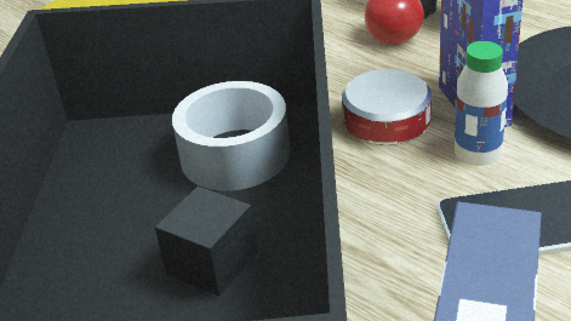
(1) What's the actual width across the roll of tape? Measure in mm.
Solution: approx. 93 mm
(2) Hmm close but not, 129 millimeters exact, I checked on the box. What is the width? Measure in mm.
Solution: 129 mm
